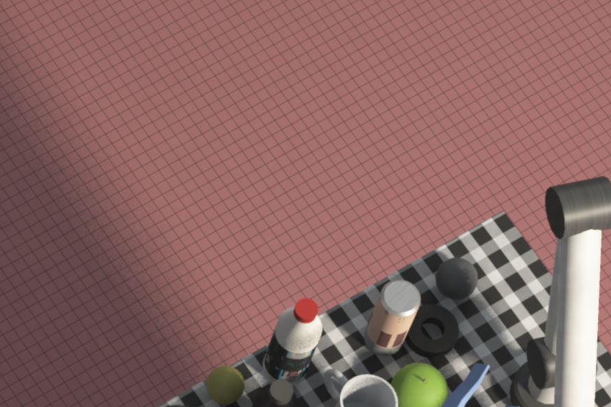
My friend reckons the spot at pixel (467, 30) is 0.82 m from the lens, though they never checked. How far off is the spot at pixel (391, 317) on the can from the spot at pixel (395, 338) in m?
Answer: about 0.06 m
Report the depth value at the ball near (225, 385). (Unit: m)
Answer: about 4.67 m
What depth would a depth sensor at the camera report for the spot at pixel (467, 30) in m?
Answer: about 6.07 m
